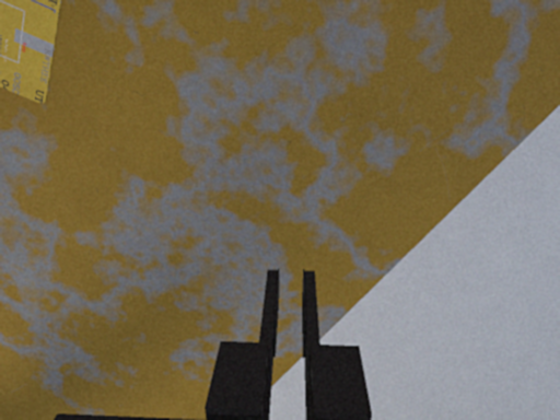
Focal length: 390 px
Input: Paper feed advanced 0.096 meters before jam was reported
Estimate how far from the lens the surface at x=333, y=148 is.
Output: 0.235 meters.
